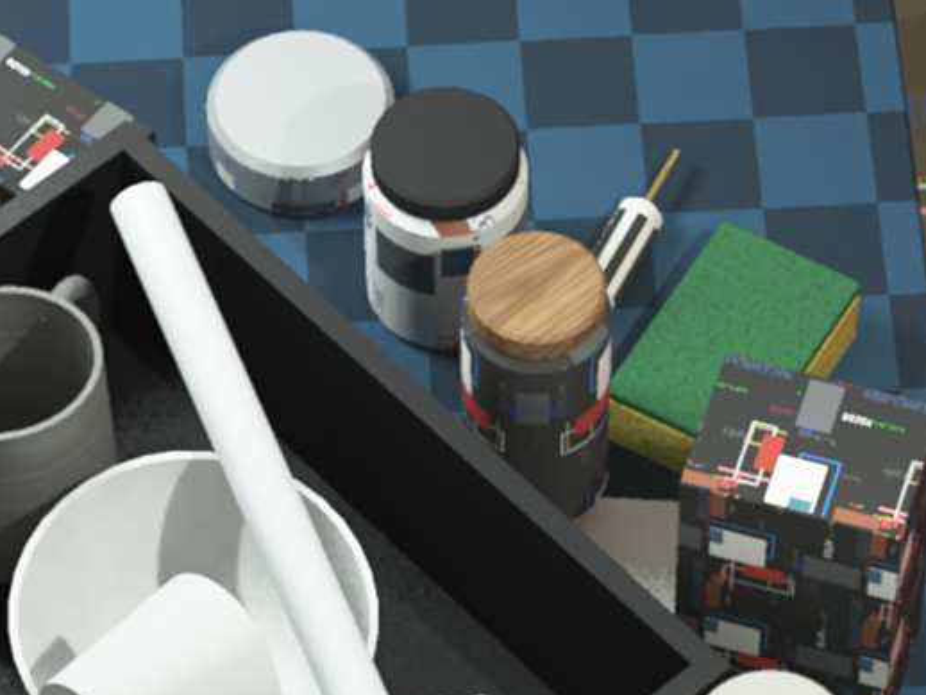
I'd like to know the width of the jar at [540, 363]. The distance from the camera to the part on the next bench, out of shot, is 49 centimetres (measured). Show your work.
Distance from the camera ≈ 247.4 cm
Edges: (462, 376), (608, 376)
Span in pixels = 608 − 462 = 146 px
Focal length ≈ 5830 px
Actual span = distance from the camera × span in pixels / focal length = 247.4 × 146 / 5830 = 6.2 cm
